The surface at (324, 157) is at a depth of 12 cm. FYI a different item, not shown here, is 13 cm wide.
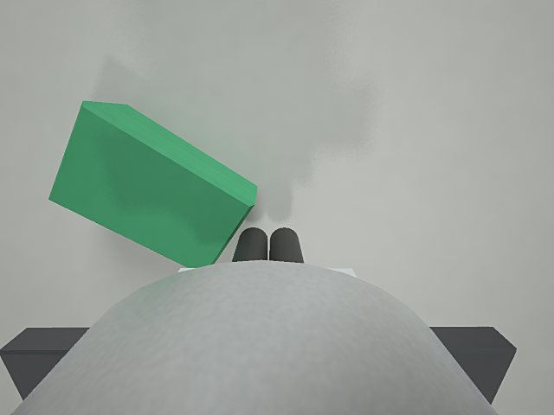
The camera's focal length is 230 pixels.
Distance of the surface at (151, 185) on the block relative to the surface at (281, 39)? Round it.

about 8 cm

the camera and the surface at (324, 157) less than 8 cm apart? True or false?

false

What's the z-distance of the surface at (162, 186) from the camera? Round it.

about 9 cm

